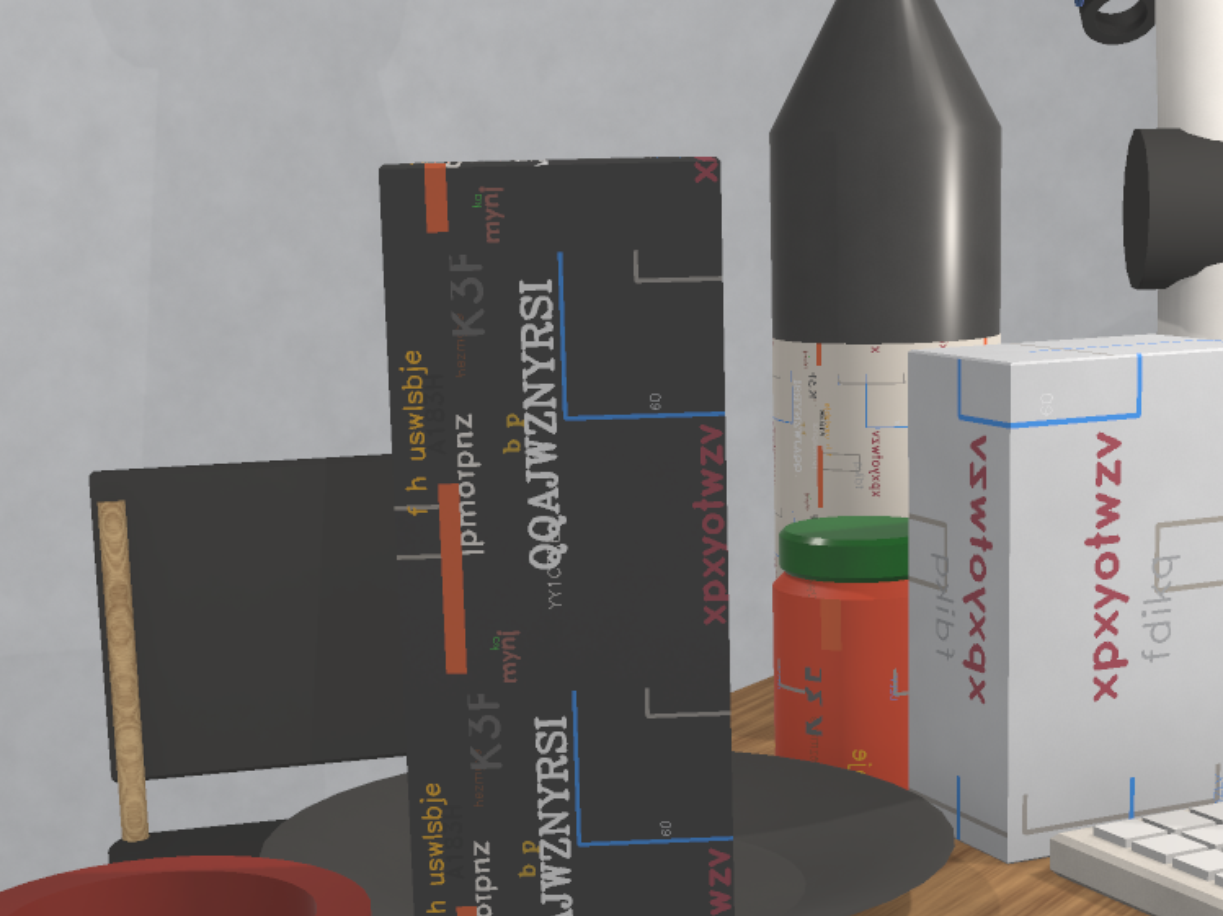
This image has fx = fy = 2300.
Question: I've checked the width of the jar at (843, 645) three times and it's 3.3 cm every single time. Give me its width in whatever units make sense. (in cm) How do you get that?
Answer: Real size = 3.3 cm (given)
So the width is 3.3 cm.
